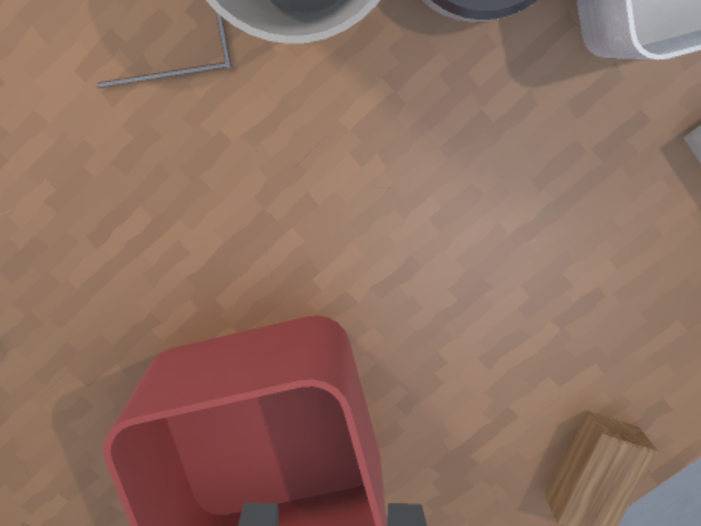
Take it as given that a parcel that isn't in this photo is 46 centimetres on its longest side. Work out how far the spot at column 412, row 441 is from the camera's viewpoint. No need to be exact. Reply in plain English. The camera is separated from the spot at column 412, row 441 by 46 centimetres.
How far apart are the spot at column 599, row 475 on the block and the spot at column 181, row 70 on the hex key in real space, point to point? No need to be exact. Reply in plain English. The Euclidean distance from the spot at column 599, row 475 on the block to the spot at column 181, row 70 on the hex key measures 34 centimetres.
